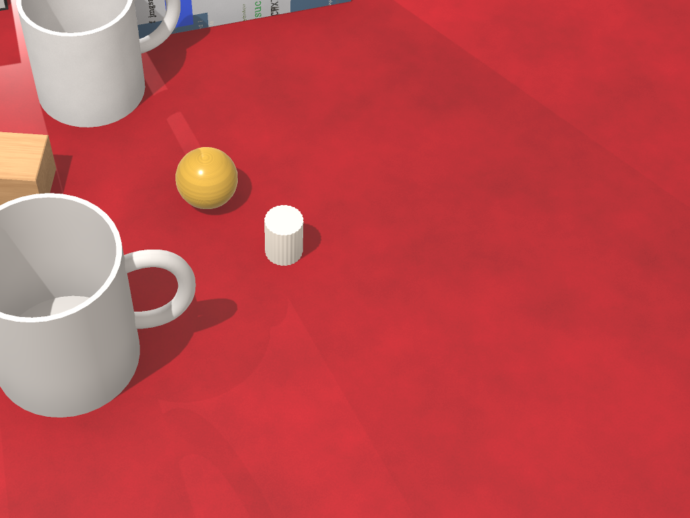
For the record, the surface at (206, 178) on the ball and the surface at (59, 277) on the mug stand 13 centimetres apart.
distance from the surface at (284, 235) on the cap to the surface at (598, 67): 35 centimetres
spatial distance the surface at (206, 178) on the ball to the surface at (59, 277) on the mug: 13 centimetres
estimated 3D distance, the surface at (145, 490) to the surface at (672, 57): 59 centimetres
